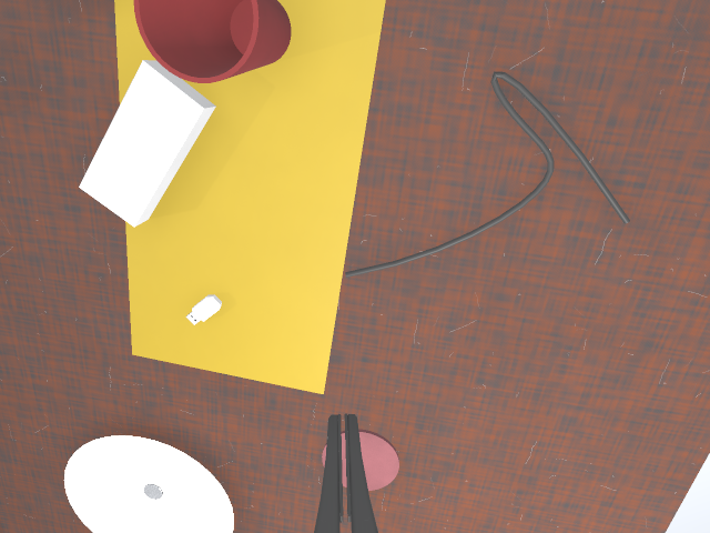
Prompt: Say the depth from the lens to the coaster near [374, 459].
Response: That's 511mm.

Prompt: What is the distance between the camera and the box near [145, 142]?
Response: The depth is 381mm.

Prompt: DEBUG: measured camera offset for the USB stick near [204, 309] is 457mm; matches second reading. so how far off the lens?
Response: It's 457mm away.

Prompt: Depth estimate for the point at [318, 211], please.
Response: That's 412mm.

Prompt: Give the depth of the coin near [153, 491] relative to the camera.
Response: The camera is 574mm from the coin near [153, 491].

